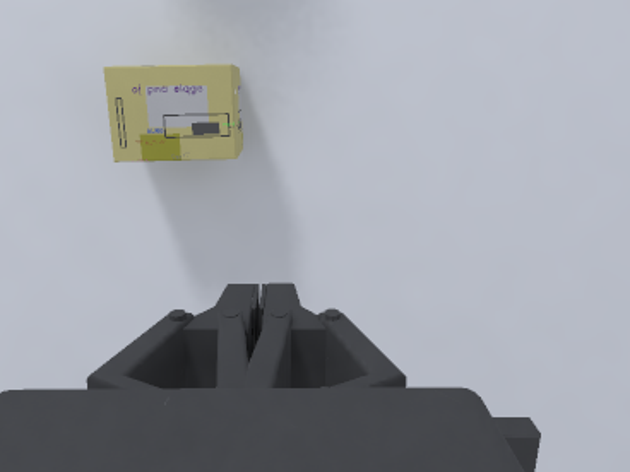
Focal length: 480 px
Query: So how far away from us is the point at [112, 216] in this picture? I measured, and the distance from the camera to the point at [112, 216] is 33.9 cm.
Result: 33.9 cm
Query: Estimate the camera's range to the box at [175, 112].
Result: 26.9 cm
